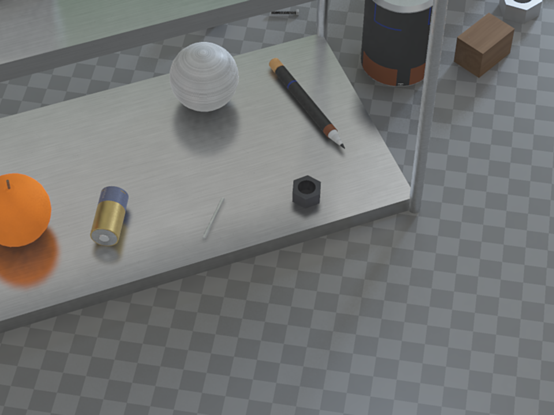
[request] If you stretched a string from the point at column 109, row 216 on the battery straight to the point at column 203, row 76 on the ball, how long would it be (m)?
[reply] Roughly 0.17 m.
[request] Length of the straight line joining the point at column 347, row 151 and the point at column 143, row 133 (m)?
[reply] Just about 0.2 m.
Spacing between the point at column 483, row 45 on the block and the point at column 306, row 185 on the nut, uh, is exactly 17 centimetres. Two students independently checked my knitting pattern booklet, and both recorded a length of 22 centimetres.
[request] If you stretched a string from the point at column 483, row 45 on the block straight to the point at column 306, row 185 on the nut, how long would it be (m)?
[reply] It comes to 0.17 m.
